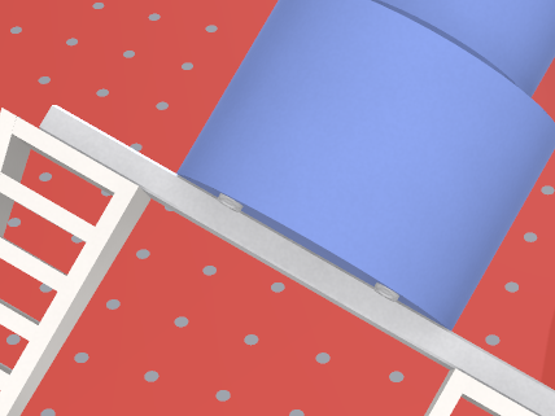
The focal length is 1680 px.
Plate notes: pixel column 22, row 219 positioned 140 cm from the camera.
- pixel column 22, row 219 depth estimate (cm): 140
